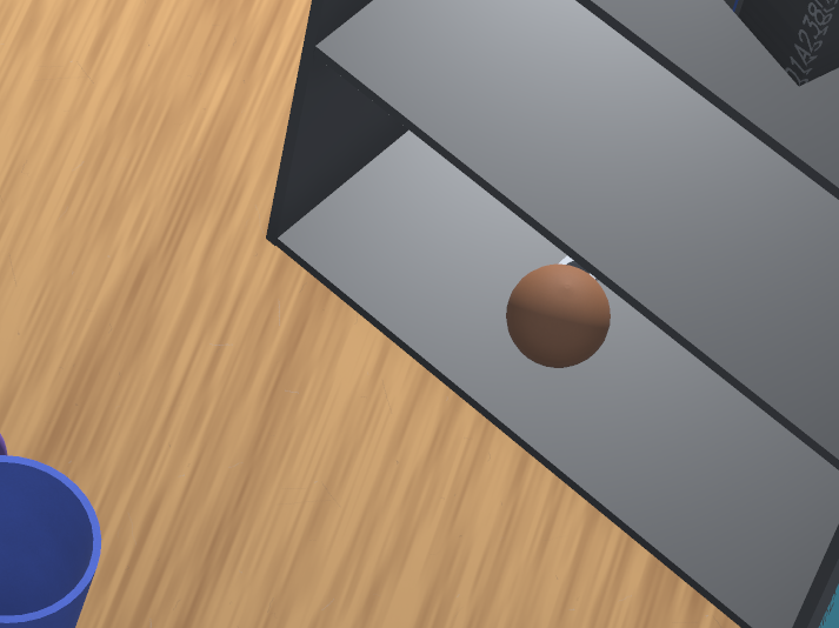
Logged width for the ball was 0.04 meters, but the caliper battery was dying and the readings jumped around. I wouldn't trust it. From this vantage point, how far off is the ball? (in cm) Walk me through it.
Physical size ≈ 4.2 cm
Opposite edges: (506, 316), (610, 316)
Size in pixels = 610 − 506 = 104 px
Focal length ≈ 3830 px
Depth = focal length × physical size ÷ size in pixels = 3830 × 4.2 ÷ 104 = 154.7 cm
